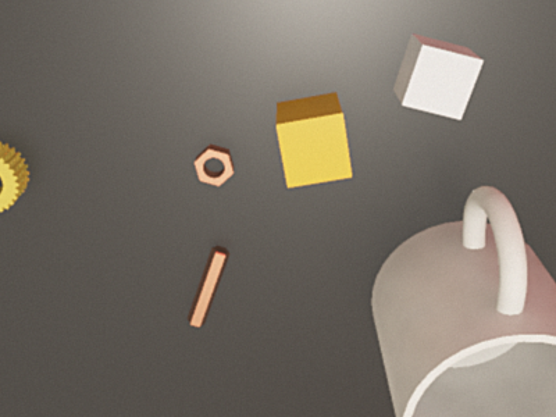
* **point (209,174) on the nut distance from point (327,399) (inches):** 5.9
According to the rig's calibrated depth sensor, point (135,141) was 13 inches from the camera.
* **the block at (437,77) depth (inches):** 11.5
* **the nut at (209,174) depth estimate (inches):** 13.1
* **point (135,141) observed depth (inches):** 13
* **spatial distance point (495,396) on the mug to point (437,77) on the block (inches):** 6.5
